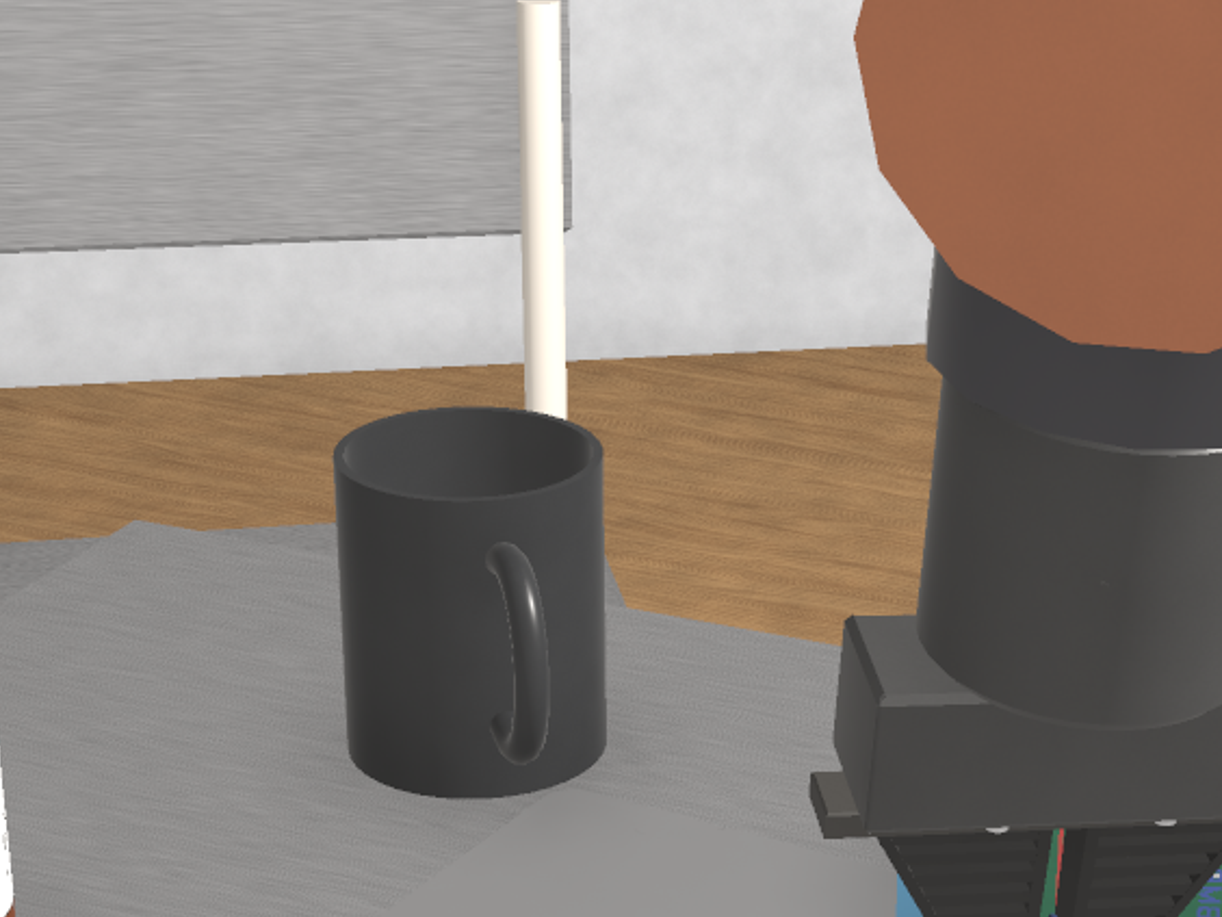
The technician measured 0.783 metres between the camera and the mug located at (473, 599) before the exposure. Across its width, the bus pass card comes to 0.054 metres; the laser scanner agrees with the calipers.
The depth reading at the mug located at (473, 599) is 0.783 metres.
